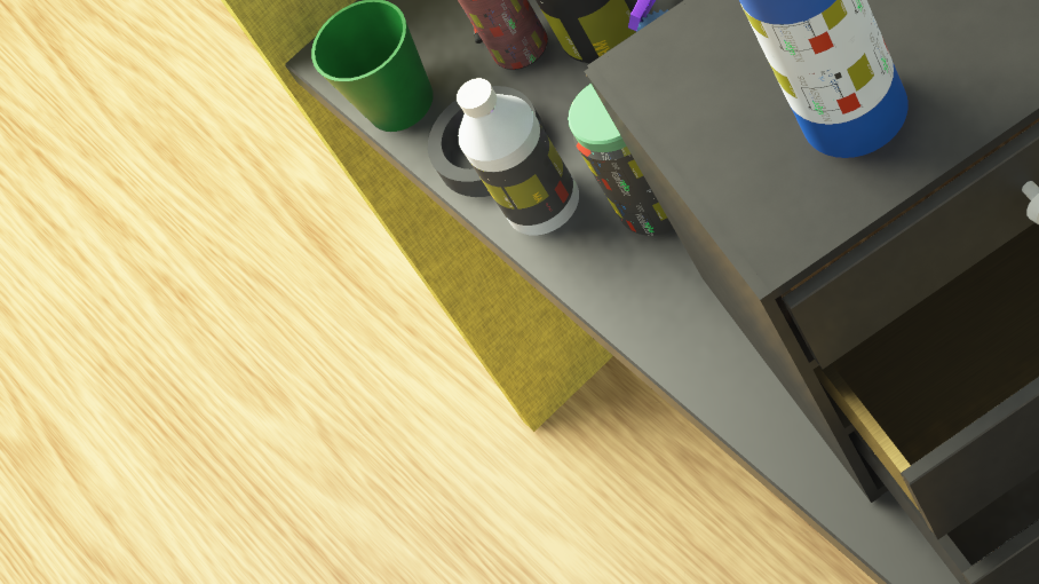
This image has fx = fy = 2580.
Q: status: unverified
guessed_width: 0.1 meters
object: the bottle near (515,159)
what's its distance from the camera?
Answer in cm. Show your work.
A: Physical size ≈ 6.6 cm
Edges: (478, 176), (546, 134)
Apparent size = √((546 - 478)² + (176 - 134)²) = 80 px
Distance from the camera = focal length · physical size / apparent size = 2580 · 6.6 / 80 = 212.8 cm
